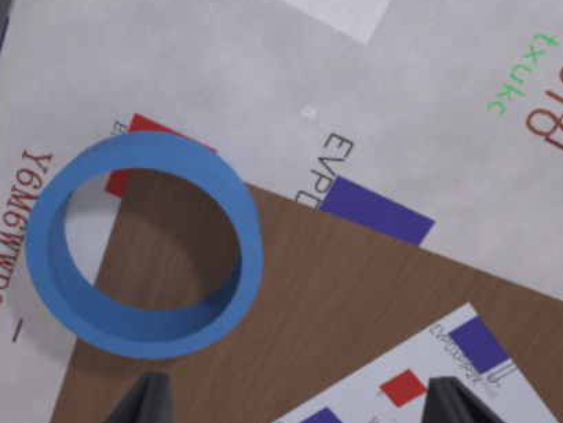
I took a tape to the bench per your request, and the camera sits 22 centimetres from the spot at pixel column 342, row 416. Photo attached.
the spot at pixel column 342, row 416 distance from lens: 22 centimetres.
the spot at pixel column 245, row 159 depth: 17 centimetres.
